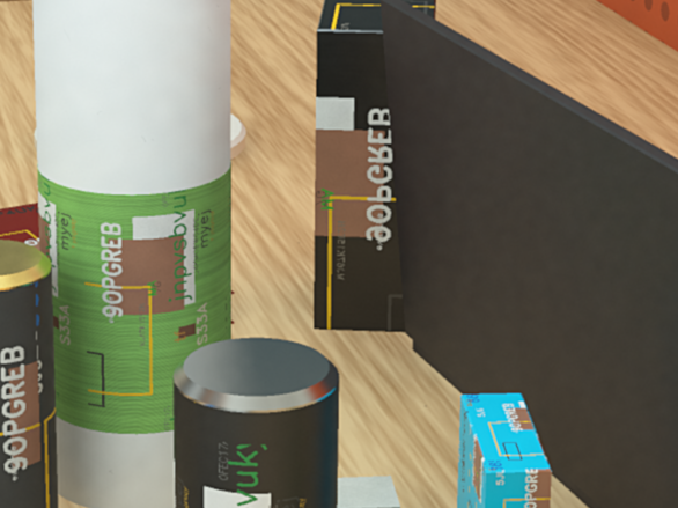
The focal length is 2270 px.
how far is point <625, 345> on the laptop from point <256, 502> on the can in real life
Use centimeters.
Just about 19 cm.
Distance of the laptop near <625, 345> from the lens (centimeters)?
That's 97.9 cm.
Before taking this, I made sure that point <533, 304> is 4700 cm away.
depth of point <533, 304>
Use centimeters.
I think there's been a mix-up: it looks like 106 cm, not 4700 cm.
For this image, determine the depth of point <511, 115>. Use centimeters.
It's about 103.5 cm away.
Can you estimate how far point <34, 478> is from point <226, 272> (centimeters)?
roughly 12.9 cm
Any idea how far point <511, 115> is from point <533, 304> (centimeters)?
Just about 9.1 cm.
